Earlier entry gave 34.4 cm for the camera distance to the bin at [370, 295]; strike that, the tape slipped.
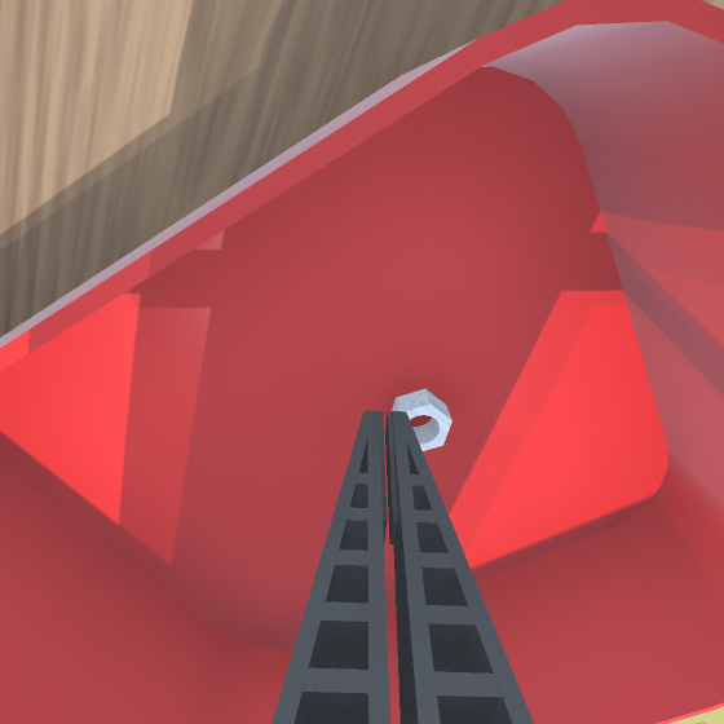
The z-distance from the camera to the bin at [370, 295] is 12.1 cm.
